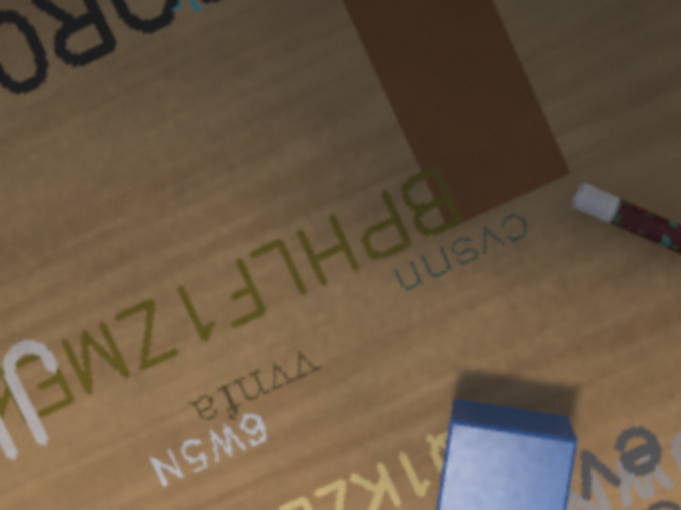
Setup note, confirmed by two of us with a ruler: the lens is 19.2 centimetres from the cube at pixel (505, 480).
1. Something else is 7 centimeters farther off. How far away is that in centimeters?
26.2 centimeters
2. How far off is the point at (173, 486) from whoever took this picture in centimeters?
22.7 centimeters
